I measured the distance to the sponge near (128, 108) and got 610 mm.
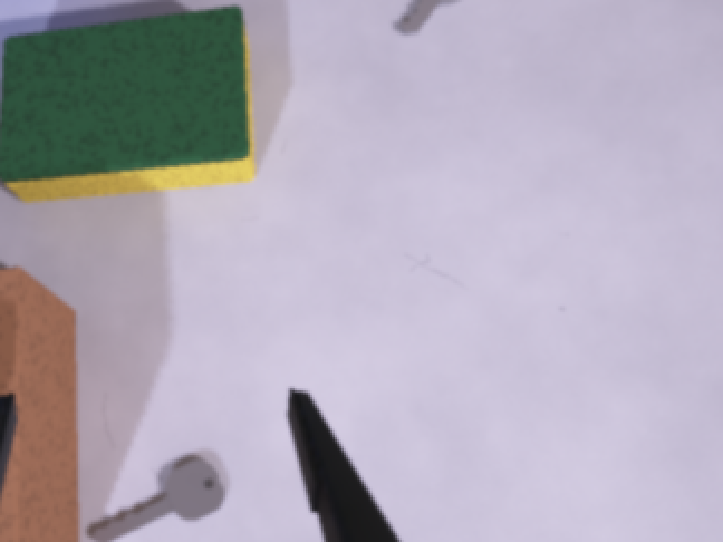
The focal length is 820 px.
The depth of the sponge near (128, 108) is 610 mm.
